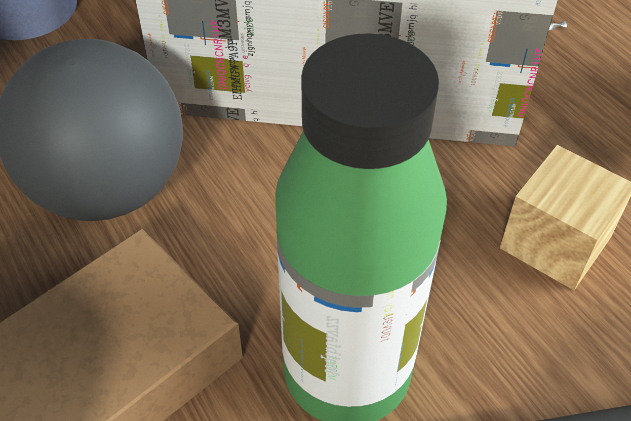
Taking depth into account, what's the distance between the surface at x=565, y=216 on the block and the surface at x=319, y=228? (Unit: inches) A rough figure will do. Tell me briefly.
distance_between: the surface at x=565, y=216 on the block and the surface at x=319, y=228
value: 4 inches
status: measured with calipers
Straight line: 4 inches.
